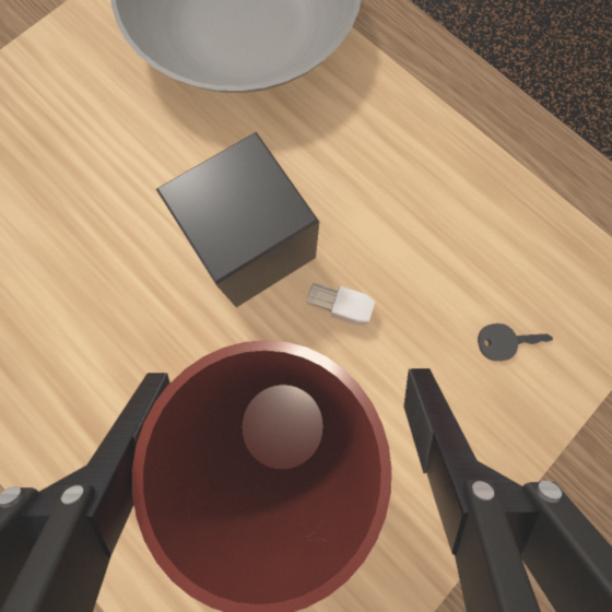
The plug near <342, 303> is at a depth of 21.4 cm.
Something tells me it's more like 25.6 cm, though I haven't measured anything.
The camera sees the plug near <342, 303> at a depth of 21.4 cm.
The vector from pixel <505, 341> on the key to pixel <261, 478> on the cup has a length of 15.6 cm.
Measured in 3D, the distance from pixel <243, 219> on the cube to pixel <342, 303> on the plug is 7.3 cm.
